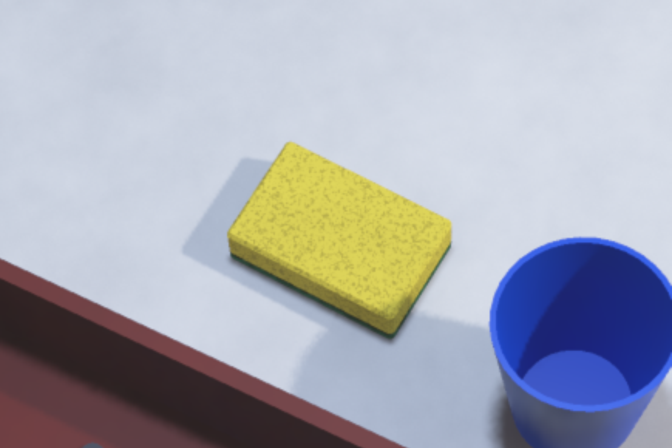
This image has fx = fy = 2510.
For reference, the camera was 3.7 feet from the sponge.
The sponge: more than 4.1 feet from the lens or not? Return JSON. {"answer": false}
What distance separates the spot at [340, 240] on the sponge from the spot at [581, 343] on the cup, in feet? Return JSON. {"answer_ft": 0.4}
